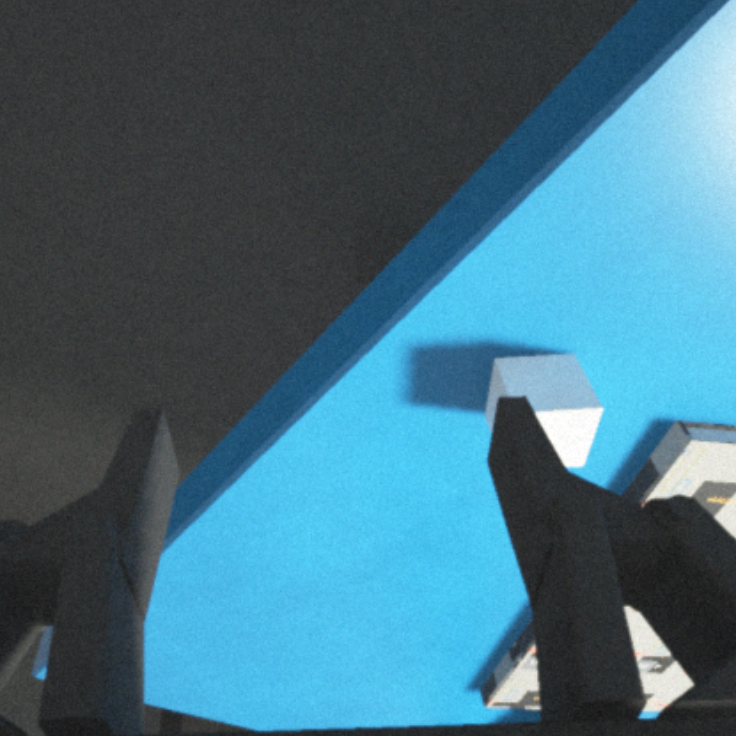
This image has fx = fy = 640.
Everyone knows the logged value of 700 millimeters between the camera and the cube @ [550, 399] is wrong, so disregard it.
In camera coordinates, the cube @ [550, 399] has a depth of 191 millimeters.
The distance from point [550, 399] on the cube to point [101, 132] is 862 millimeters.
